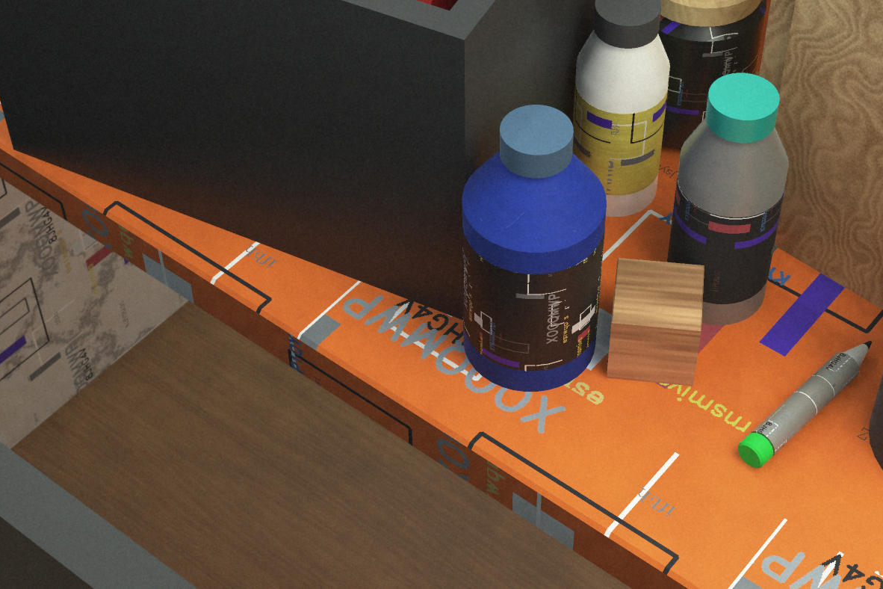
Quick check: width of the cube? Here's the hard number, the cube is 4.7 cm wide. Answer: 4.7 cm
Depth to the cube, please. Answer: ~91.3 cm
